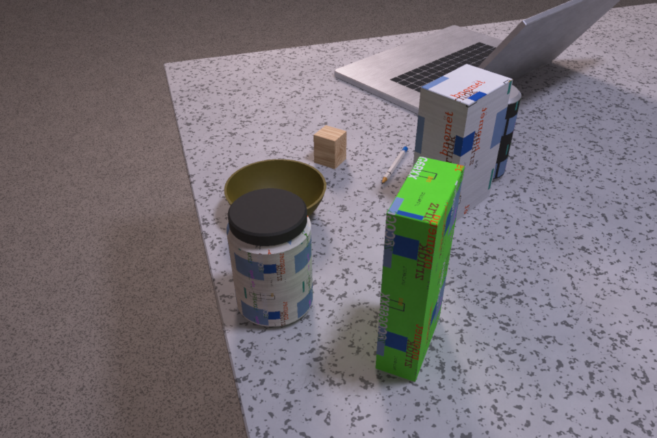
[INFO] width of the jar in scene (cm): 8
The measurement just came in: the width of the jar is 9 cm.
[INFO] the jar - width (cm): 9
